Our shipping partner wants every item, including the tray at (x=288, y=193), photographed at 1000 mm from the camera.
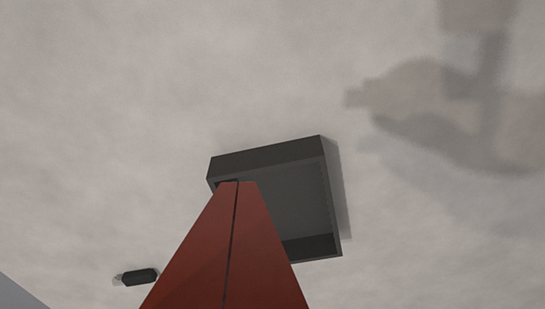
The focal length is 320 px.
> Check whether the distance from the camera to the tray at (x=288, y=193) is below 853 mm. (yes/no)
Yes.
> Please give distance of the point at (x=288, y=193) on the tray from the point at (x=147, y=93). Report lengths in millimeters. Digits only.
160
